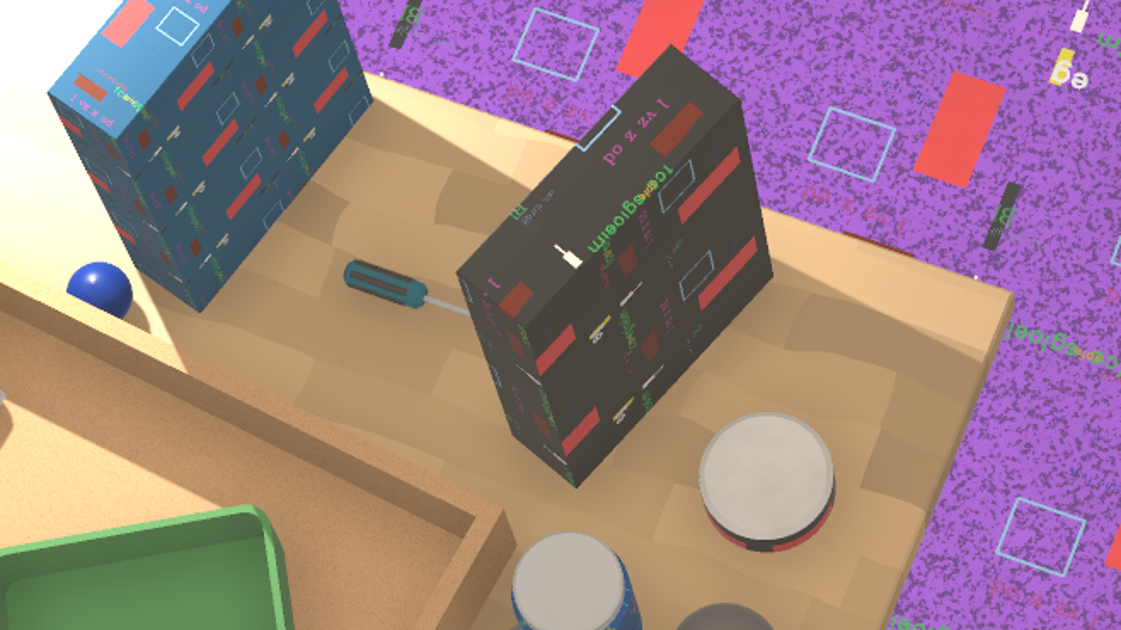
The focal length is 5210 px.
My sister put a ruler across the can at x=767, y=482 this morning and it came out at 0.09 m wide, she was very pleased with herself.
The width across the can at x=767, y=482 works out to 0.09 m.
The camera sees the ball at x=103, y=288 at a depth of 3.61 m.
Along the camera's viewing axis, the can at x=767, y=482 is 3.53 m out.
